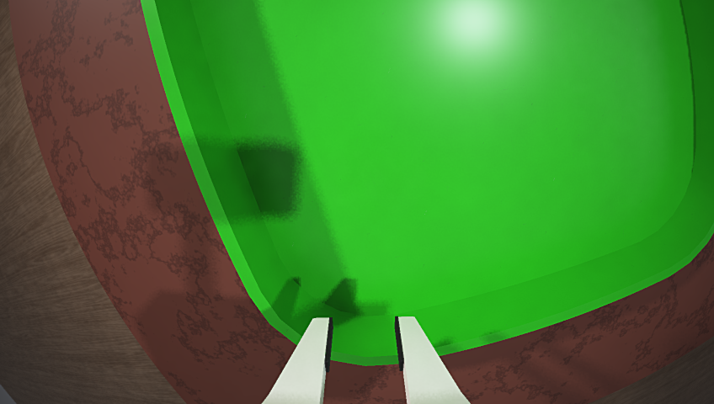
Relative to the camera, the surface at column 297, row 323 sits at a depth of 170 mm.
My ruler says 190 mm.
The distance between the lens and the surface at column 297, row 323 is 190 mm.
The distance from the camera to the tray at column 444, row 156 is 183 mm.
